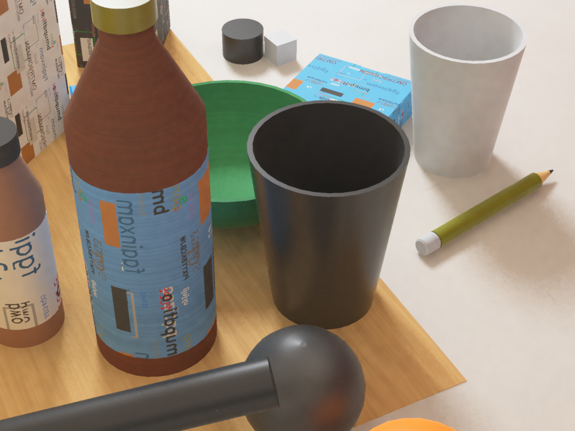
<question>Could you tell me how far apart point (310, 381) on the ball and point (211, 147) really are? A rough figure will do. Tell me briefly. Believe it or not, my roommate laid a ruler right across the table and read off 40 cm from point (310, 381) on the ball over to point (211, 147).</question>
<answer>Straight line: 40 cm.</answer>
